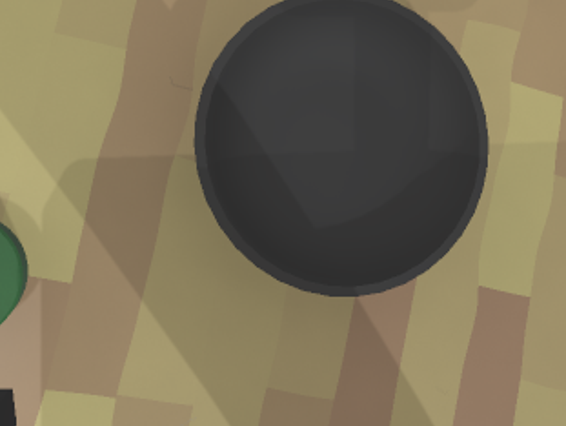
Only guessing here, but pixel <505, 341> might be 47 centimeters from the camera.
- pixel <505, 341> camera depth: 28.1 centimeters
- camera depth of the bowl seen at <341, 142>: 26.4 centimeters
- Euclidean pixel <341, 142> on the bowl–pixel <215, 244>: 5 centimeters
